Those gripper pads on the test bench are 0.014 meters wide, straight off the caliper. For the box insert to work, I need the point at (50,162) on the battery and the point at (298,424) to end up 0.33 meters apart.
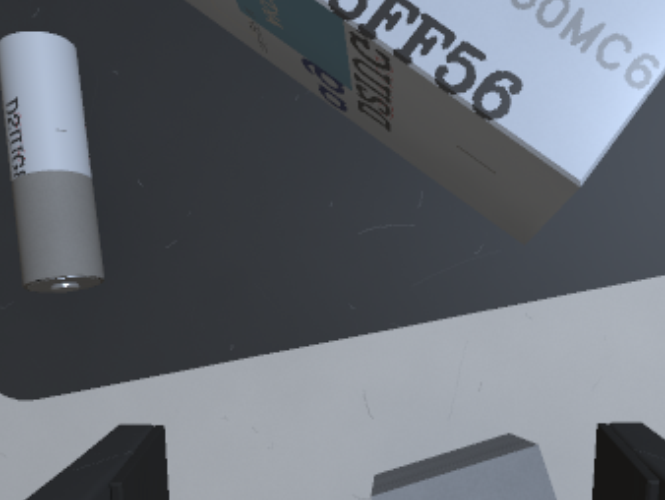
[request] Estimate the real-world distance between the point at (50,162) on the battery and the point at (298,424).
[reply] 0.098 meters
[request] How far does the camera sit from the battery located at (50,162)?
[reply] 0.197 meters
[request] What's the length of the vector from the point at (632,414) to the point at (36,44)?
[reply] 0.195 meters
